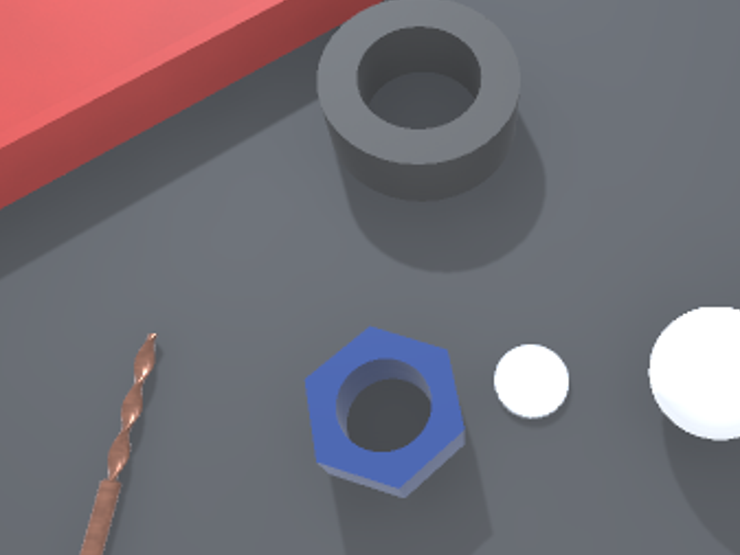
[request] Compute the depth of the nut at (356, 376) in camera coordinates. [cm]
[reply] 17.9 centimeters
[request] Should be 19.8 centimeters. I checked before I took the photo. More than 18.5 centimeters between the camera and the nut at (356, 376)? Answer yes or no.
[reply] yes
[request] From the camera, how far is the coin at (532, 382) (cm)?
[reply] 20.3 centimeters
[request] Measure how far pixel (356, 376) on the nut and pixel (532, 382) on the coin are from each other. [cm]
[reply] 4.7 centimeters
